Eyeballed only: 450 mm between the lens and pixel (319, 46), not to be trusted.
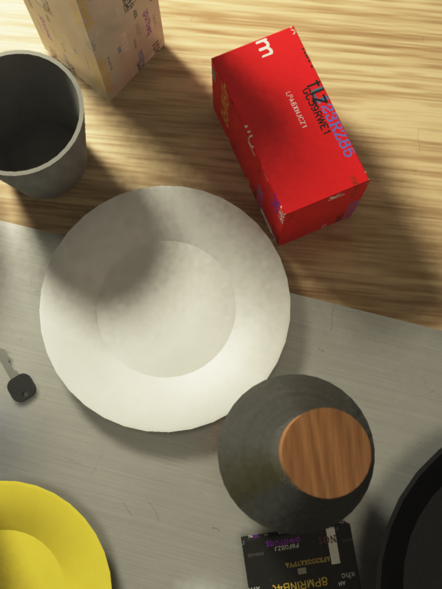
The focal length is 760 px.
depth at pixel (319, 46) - 616 mm
